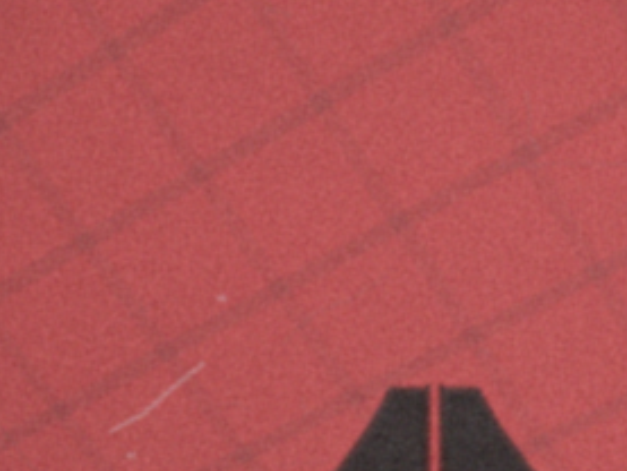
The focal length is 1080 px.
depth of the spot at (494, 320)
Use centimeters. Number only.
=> 18.8
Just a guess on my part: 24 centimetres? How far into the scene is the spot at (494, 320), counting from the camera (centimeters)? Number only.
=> 18.8
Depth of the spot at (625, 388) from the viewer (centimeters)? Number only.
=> 18.9
